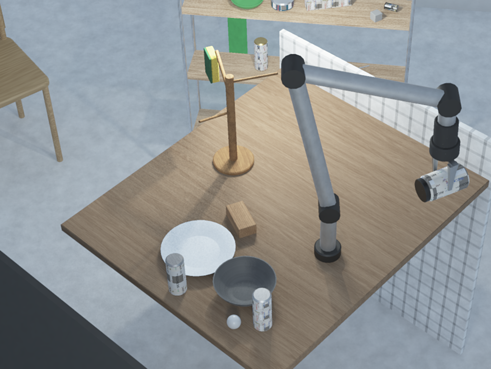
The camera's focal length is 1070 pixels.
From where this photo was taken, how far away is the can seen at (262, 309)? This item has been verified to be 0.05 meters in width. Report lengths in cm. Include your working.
True span ≈ 5.0 cm, as given
Edge pixels: (252, 309), (271, 309)
Span in the image = 271 − 252 = 19 px
Depth = focal length × true span / span in the image = 1070 × 5.0 / 19 = 281.6 cm
